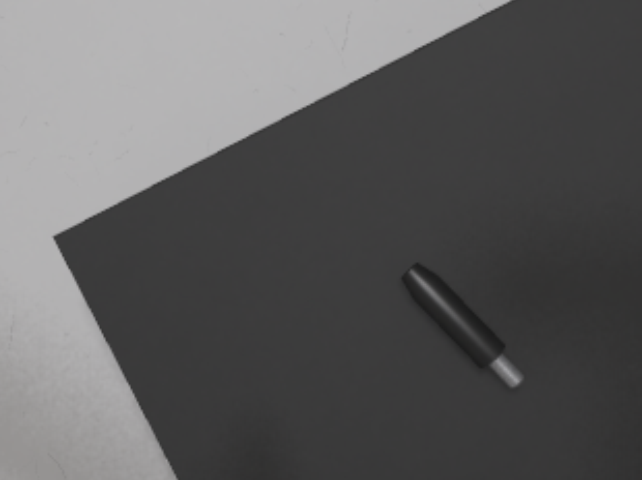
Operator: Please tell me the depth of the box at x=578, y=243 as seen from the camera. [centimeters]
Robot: 34.1 cm
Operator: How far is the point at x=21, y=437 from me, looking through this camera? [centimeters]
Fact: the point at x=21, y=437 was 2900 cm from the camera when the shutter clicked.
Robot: It looks closer to 46.3 cm, so I'd double-check that 2900 cm.
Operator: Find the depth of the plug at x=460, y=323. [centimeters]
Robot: 33.6 cm
